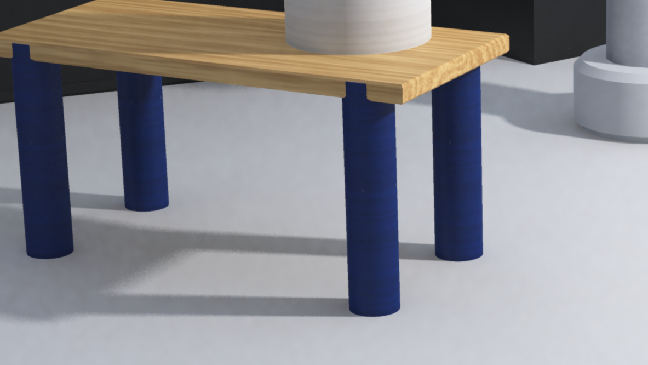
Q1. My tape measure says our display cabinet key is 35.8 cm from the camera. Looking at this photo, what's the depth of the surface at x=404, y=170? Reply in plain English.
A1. The camera is 104 cm from the surface at x=404, y=170.

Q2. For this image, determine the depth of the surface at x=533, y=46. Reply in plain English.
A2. Estimated at 122.4 cm.

